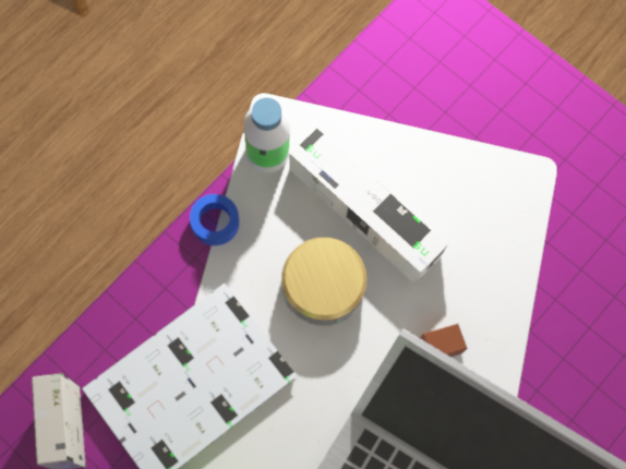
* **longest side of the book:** 7 inches
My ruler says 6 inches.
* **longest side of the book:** 6 inches
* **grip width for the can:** 3 inches
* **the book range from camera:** 32 inches
